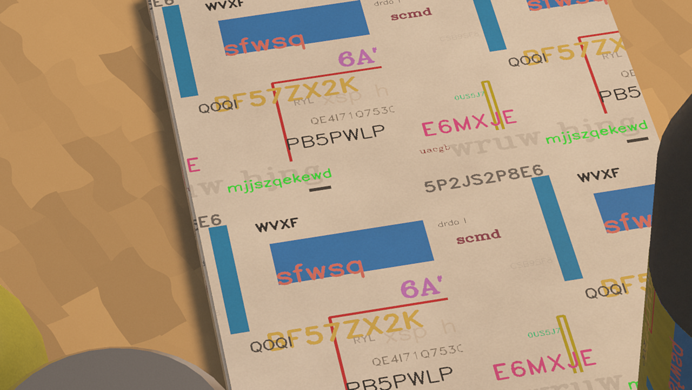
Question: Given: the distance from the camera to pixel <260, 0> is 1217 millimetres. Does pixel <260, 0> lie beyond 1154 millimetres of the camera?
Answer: Yes

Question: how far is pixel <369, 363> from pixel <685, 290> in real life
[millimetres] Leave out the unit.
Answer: 248

